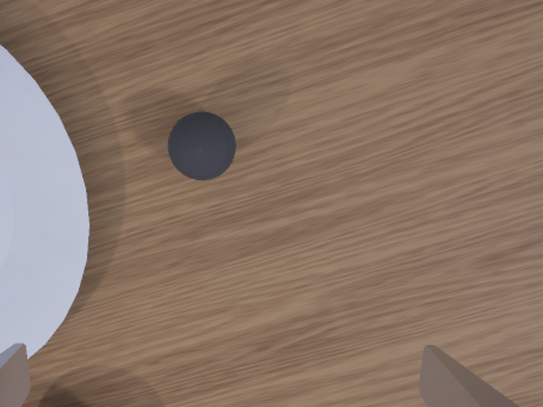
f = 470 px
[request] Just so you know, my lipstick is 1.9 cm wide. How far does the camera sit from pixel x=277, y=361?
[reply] Approximately 33.4 cm.
